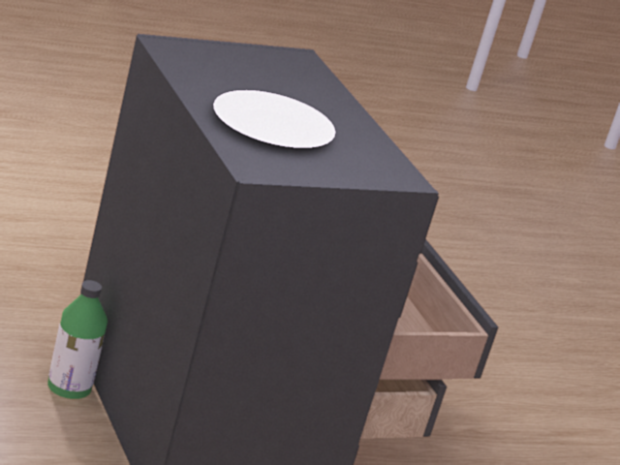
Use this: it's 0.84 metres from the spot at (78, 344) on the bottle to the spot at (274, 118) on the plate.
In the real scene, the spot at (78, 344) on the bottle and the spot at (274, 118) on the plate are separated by 0.84 metres, point to point.
